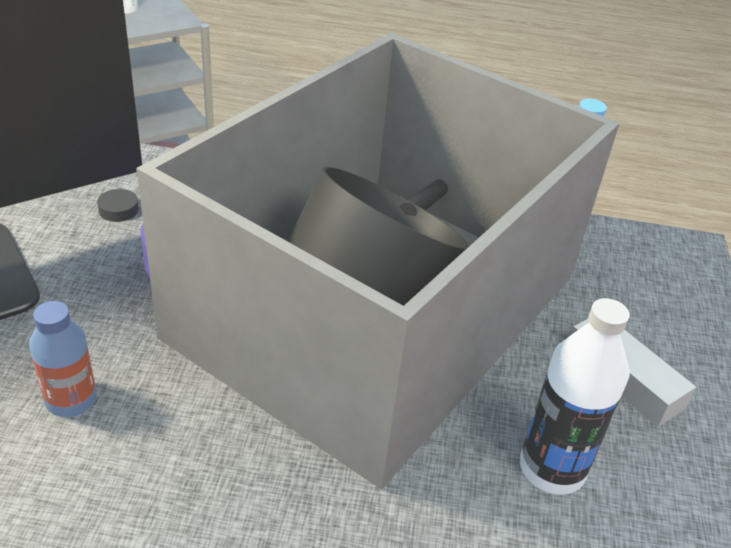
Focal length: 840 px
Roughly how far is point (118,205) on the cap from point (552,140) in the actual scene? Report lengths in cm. Close to 53.5 centimeters.
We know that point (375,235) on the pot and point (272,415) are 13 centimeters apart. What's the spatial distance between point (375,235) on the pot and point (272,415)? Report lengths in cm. Using the given value, 13 centimeters.
